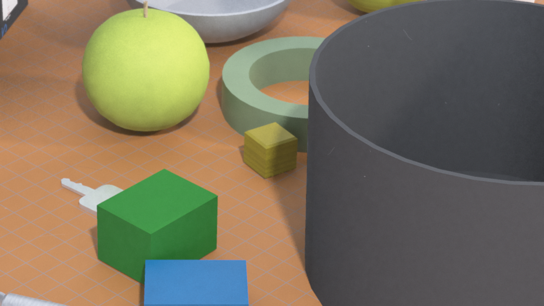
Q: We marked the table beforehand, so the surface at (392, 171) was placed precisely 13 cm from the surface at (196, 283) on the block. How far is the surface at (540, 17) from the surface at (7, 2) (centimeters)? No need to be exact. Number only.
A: 39
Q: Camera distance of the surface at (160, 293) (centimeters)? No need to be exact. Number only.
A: 83
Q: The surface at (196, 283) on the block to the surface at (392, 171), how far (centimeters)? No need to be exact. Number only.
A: 13
